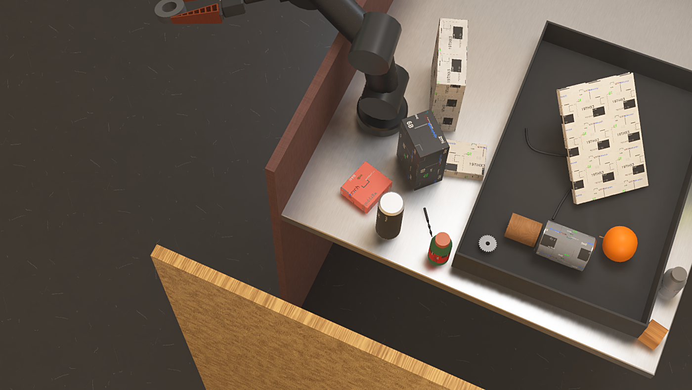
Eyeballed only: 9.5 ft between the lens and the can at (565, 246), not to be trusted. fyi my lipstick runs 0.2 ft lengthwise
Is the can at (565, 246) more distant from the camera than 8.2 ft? no
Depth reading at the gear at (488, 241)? around 7.3 ft
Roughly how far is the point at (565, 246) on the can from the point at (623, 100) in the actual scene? around 1.1 ft
